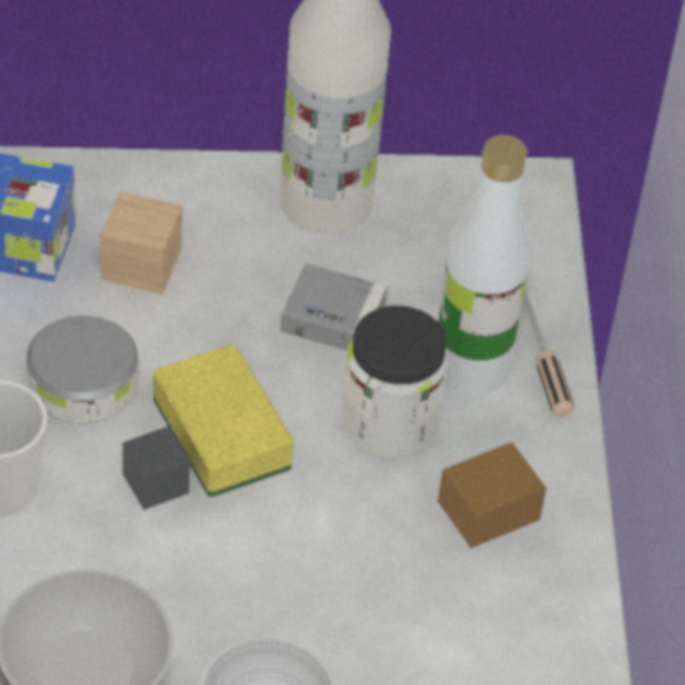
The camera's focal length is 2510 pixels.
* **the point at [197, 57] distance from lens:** 321 centimeters
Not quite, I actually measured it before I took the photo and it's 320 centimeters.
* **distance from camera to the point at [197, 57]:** 320 centimeters
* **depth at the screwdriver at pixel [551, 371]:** 192 centimeters
